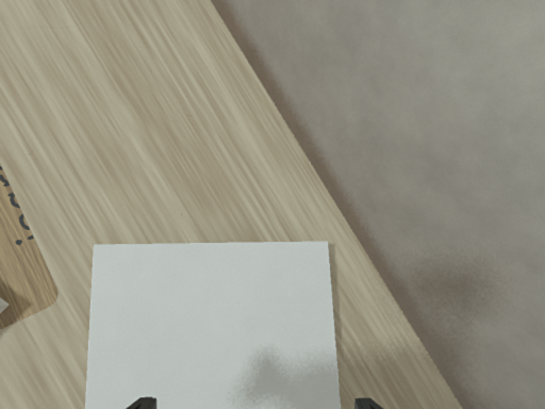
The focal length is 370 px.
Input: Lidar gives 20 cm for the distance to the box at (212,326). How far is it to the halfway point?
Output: 10 cm
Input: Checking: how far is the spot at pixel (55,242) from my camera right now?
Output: ~20.1 cm
